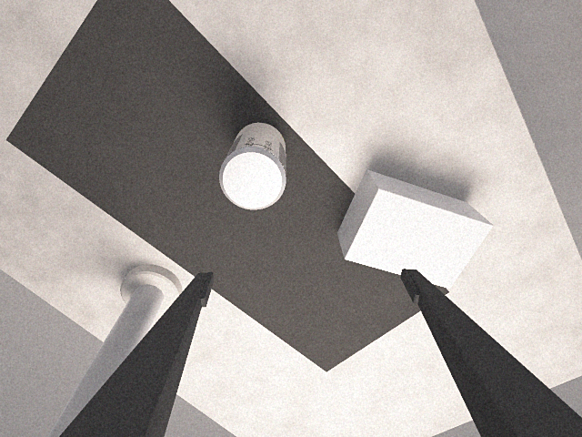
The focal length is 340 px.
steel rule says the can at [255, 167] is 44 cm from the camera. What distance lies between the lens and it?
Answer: Depth: 44 cm.
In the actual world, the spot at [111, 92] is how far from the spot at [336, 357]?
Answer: I get 74.3 cm.
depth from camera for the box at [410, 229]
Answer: 56.8 cm.
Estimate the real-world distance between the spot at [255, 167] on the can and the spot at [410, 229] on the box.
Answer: It comes to 29.2 cm.
